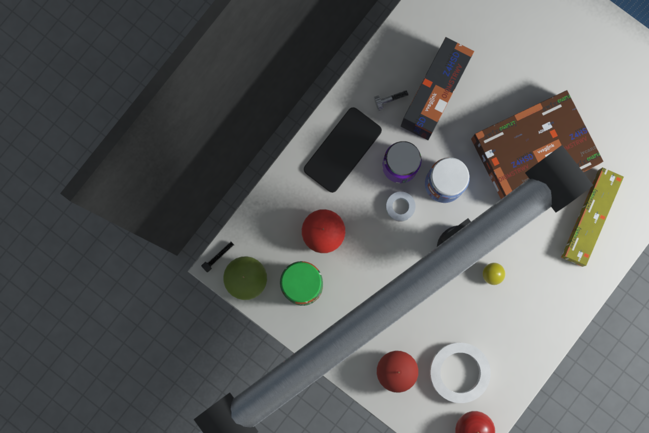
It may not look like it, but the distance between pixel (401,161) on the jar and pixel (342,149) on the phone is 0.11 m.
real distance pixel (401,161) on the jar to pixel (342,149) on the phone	0.11 m.
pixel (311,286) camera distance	1.5 m.
